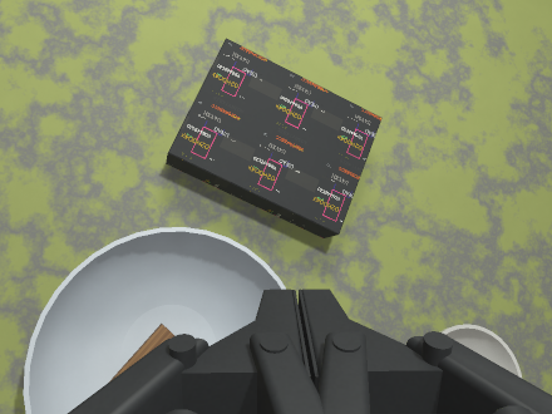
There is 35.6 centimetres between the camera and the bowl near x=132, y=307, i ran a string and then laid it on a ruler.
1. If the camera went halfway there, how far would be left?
17.8 centimetres
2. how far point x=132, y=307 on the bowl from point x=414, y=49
34.9 centimetres
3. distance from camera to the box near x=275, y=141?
37.4 centimetres
